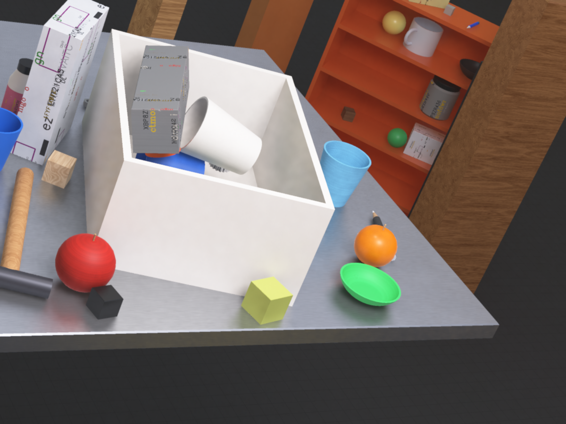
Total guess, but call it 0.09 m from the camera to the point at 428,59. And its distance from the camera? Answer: Its depth is about 3.85 m.
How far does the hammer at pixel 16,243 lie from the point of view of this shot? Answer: 1.82 m or so.
